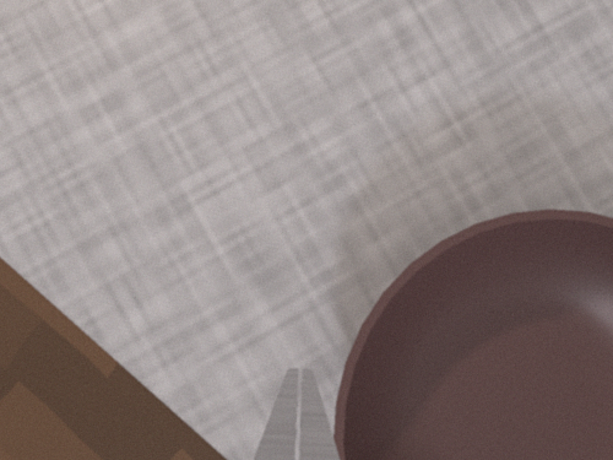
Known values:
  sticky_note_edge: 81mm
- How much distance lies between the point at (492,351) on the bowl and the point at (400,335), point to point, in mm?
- Just about 37mm.
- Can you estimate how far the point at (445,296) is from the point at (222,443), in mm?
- Roughly 95mm.
